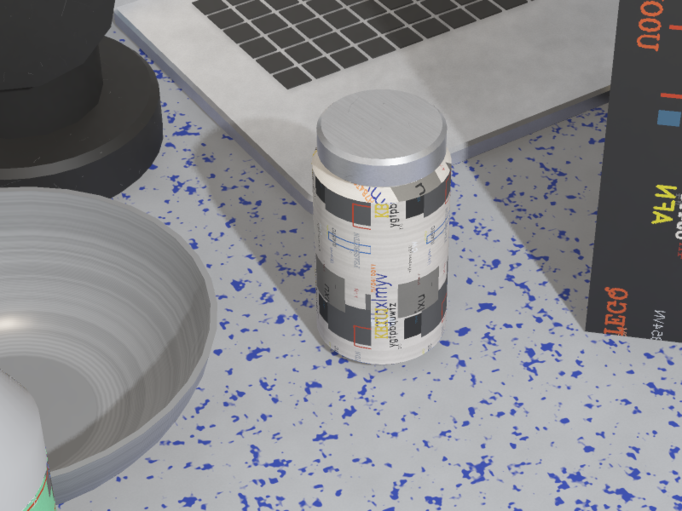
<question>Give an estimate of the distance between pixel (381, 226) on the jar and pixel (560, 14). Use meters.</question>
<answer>0.324 meters</answer>
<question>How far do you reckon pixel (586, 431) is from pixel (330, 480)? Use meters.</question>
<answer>0.118 meters</answer>
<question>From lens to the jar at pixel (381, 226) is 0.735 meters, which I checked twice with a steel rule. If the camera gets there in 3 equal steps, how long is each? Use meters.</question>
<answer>0.245 meters</answer>
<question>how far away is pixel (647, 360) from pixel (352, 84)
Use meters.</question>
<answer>0.255 meters</answer>
